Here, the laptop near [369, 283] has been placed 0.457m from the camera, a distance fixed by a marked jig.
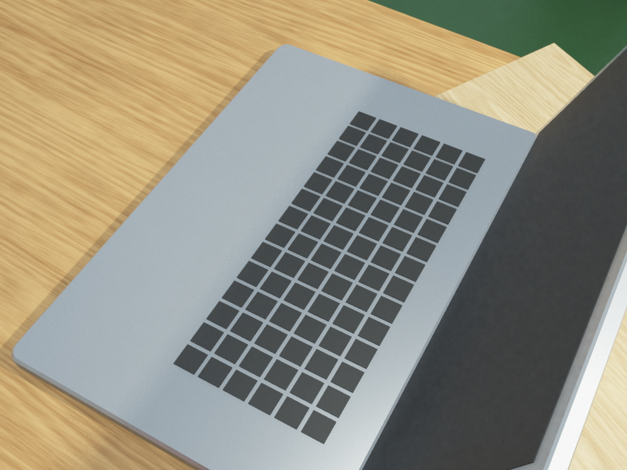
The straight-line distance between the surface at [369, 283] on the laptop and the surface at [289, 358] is 0.068m.
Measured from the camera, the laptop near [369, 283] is 0.457m away.
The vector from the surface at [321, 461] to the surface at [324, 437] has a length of 0.012m.
